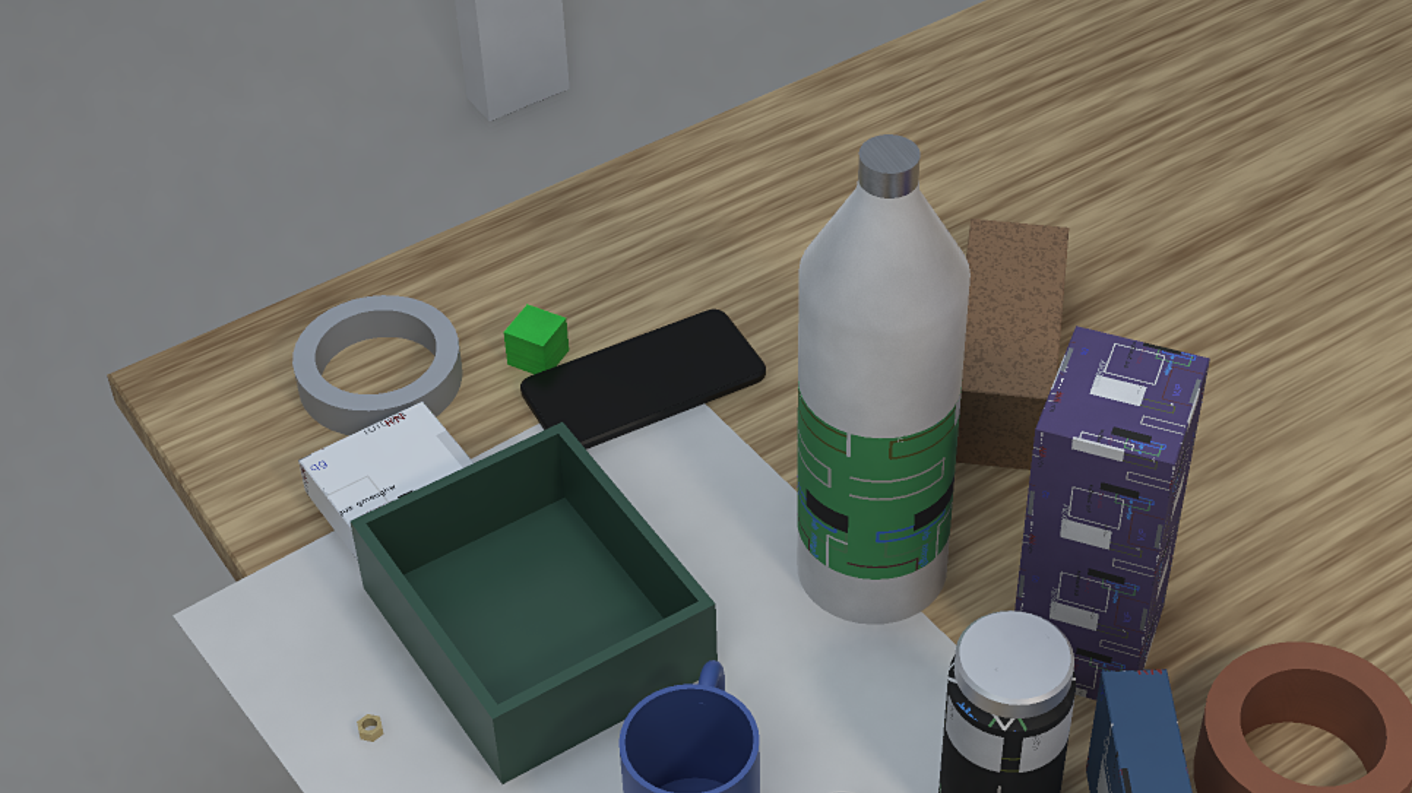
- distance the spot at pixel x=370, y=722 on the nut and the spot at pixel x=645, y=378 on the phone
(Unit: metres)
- approx 0.3m
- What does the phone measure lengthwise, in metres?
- I'd put the phone at 0.14m.
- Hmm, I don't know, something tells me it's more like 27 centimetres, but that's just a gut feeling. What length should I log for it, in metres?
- 0.14m.
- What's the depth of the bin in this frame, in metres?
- Depth: 1.32m.
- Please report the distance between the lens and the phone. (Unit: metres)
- 1.43m, roughly.
